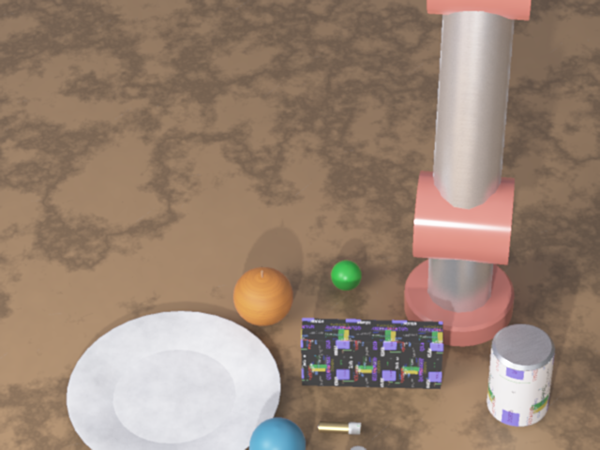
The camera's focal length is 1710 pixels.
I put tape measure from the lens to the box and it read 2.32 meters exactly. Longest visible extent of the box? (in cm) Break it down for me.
Distance from the camera = 232.0 cm (as stated)
Opposite edges: (300, 351), (442, 355)
Size in pixels = √((442 − 300)² + (355 − 351)²) = 142 px
Physical size = distance from the camera × size in pixels ÷ focal length = 232.0 × 142 ÷ 1710 = 19.3 cm
